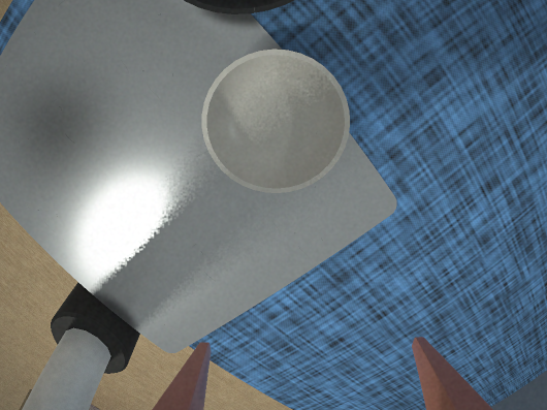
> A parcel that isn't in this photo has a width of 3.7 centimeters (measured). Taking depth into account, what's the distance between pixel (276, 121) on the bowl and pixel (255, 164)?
3 centimeters.
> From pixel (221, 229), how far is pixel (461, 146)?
18.2 centimeters.
